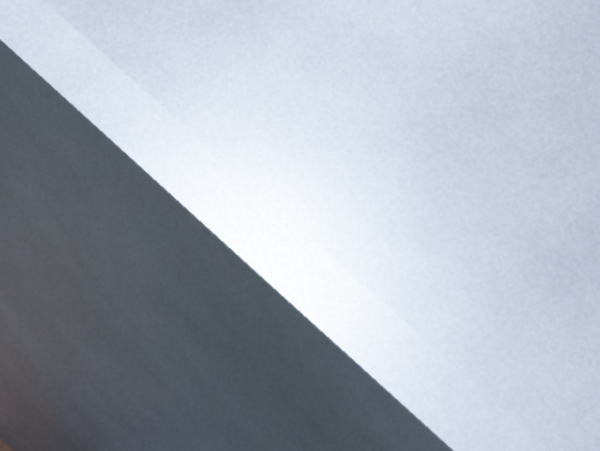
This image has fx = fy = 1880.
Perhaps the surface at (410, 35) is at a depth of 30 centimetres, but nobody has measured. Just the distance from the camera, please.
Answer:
That's 32.7 centimetres.
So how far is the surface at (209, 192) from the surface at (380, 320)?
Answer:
About 3.7 centimetres, straight-line.
